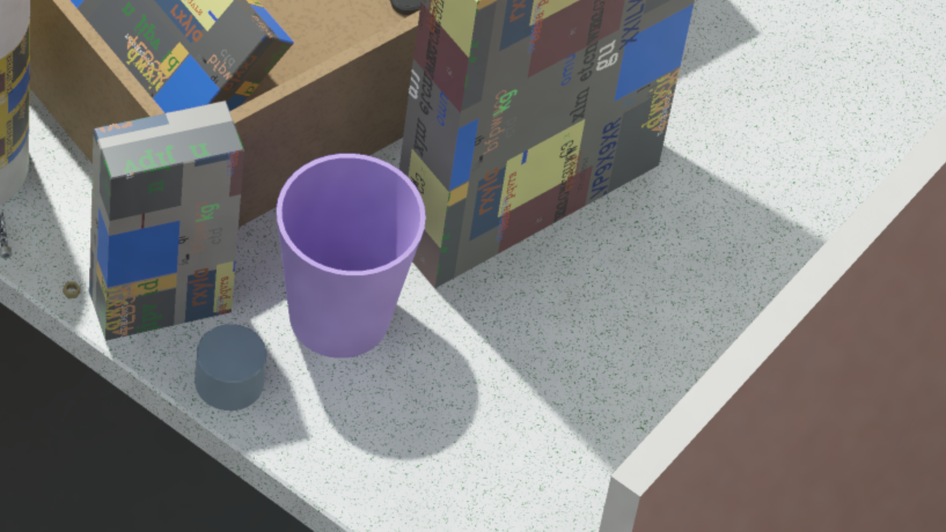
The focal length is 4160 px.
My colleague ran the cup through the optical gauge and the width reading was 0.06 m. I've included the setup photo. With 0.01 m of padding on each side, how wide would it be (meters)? It works out to 0.08 m.
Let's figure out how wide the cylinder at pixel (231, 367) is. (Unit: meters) 0.03 m
